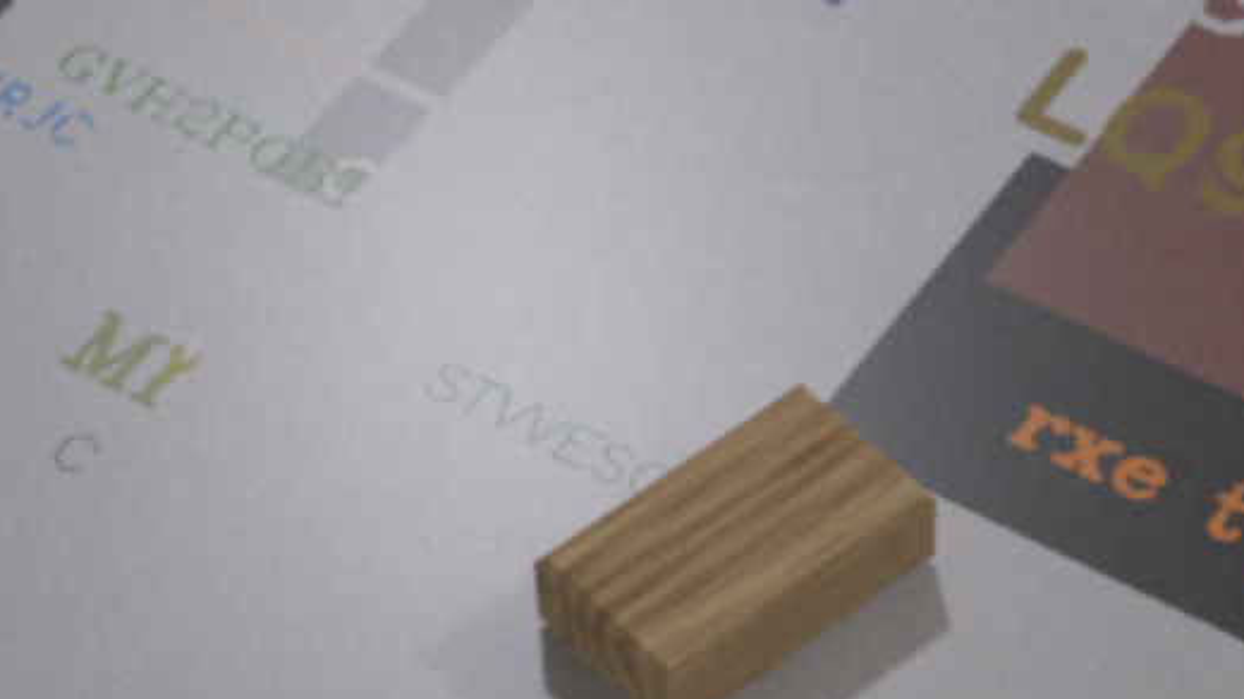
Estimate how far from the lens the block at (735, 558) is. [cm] around 65.5 centimeters
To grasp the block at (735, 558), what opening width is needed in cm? around 3.3 centimeters
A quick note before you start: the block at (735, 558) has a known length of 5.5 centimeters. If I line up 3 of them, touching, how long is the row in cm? 16.5 centimeters
